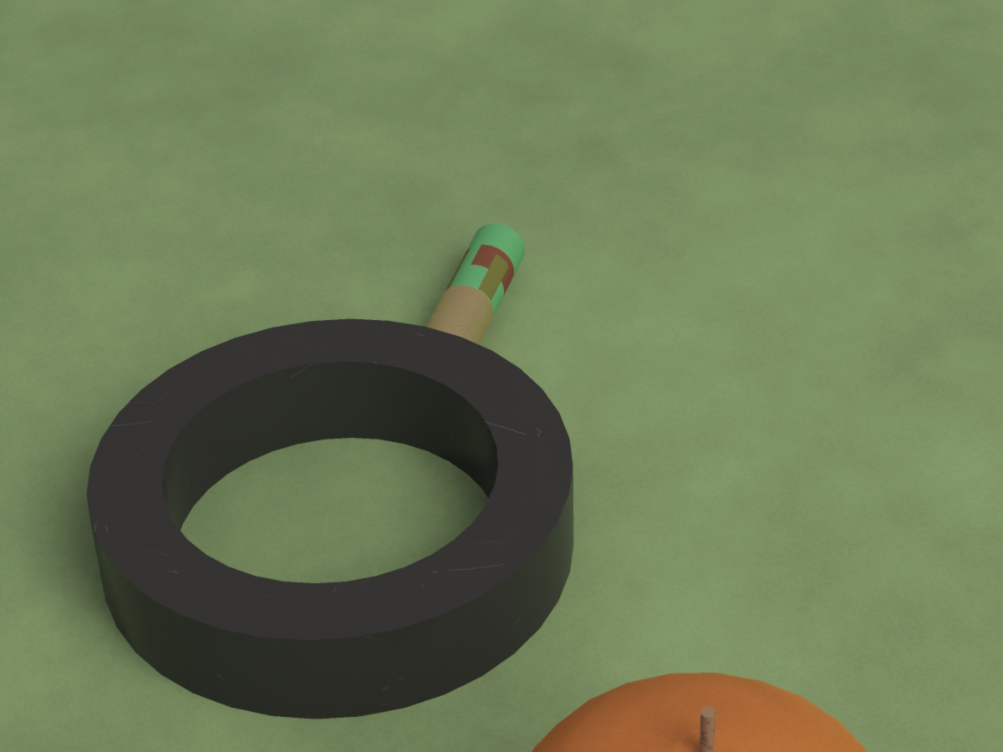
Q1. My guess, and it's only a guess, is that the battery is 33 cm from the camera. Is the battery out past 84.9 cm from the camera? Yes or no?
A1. No.

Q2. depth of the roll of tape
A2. 47.2 cm.

